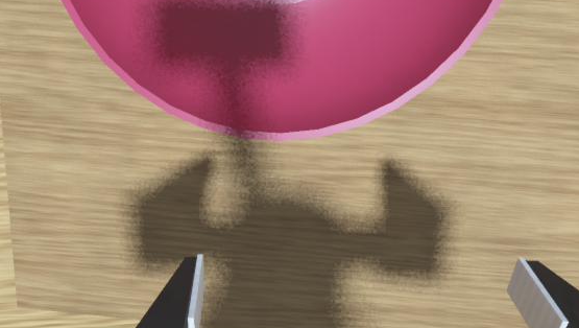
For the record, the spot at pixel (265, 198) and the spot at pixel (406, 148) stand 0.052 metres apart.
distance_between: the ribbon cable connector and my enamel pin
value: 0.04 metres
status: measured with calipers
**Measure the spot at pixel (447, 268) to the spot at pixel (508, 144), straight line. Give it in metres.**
I get 0.049 metres.

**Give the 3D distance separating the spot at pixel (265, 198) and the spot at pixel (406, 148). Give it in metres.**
0.052 metres, as you mentioned.

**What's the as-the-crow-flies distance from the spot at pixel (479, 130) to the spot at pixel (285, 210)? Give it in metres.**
Straight line: 0.071 metres.

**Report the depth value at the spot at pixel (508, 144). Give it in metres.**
Depth: 0.177 metres.

